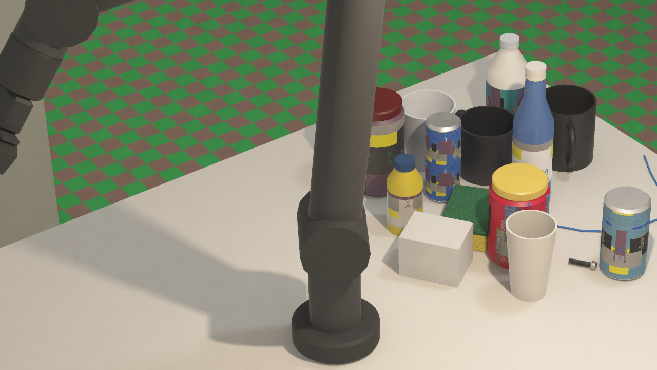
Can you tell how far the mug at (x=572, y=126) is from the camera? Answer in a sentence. The depth of the mug at (x=572, y=126) is 2.88 m.
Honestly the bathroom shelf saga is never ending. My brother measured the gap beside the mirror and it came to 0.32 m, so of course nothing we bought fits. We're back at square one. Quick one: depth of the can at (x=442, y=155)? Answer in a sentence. The distance between the lens and the can at (x=442, y=155) is 2.82 m.
